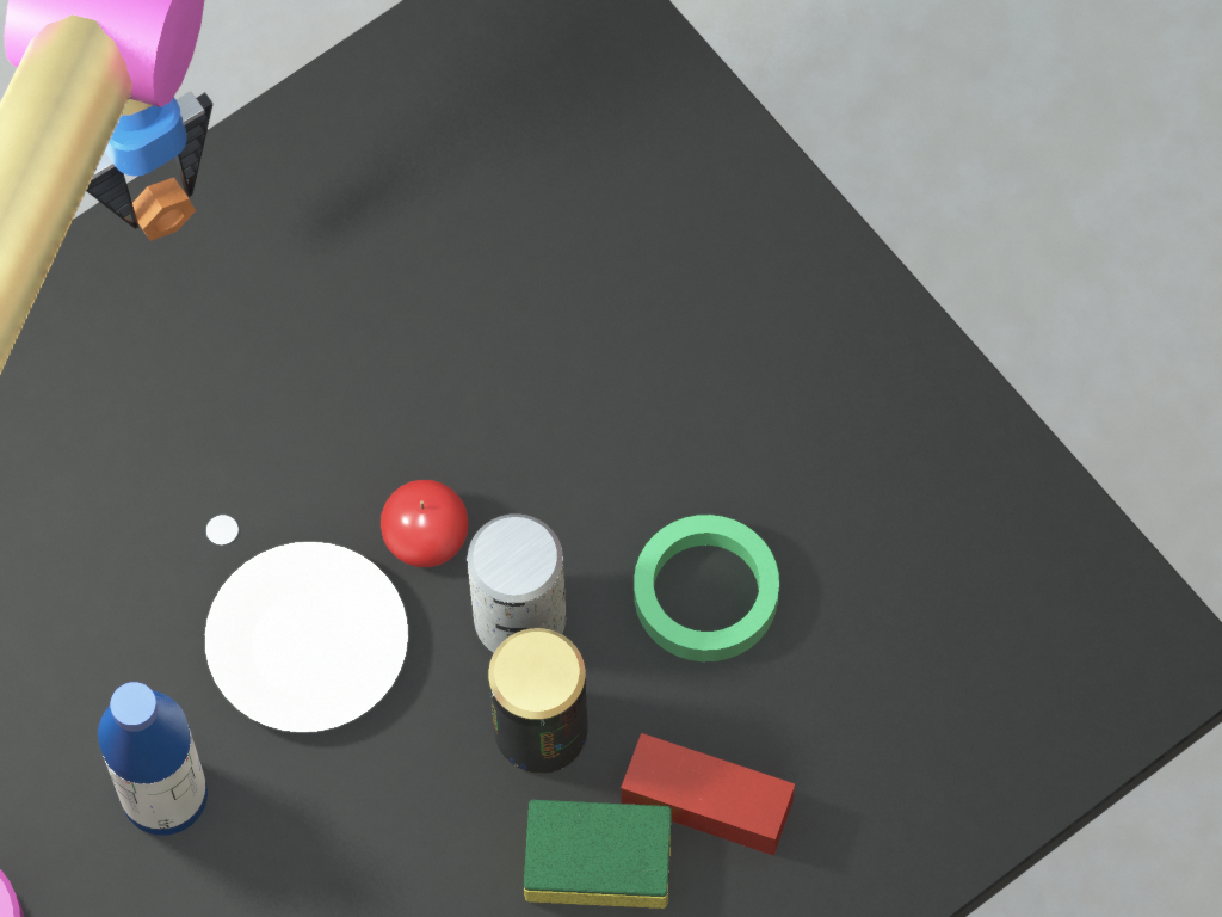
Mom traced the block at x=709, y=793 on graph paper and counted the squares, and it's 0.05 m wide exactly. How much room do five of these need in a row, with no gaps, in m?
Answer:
0.25 m.
